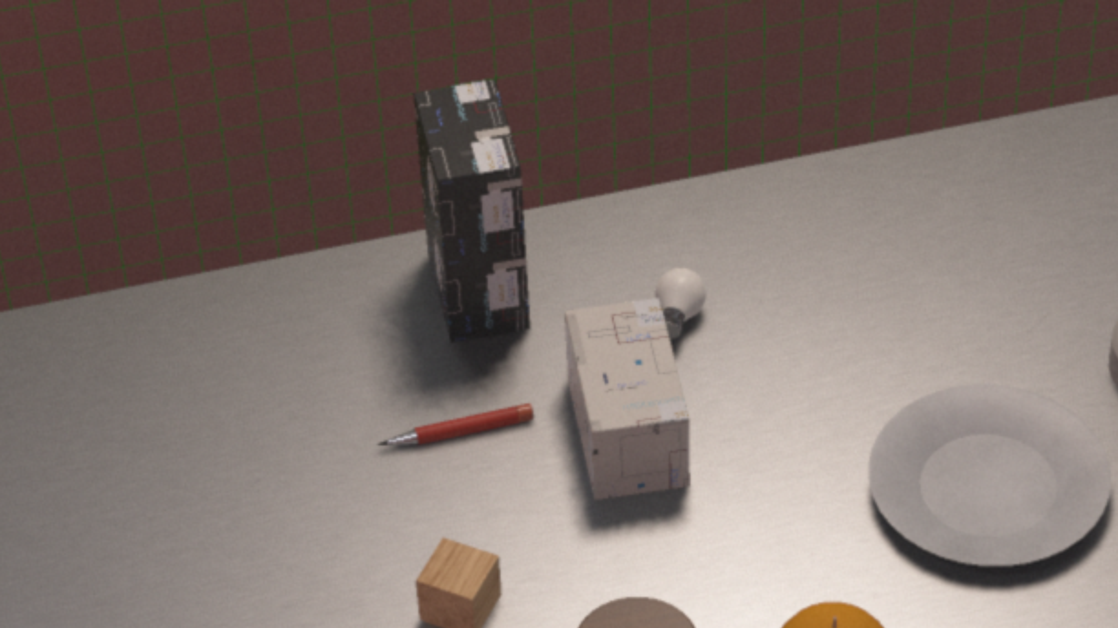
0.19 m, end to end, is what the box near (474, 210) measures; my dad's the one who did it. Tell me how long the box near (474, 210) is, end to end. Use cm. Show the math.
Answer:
True size = 19.0 cm, as given
Answer: 19.0 cm
